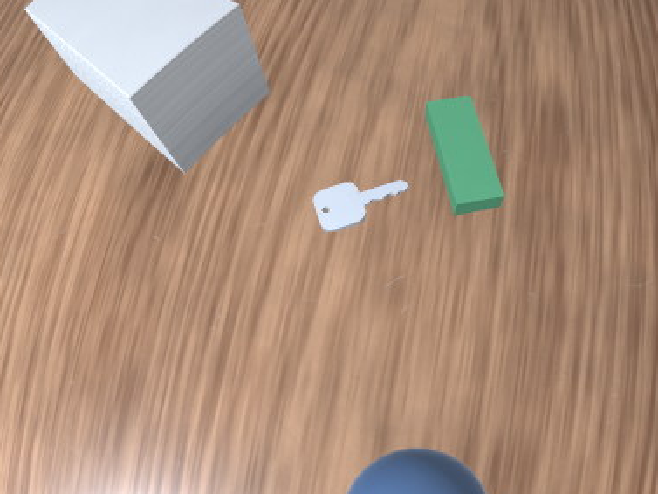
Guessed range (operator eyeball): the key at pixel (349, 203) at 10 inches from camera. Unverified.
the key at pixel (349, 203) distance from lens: 12 inches
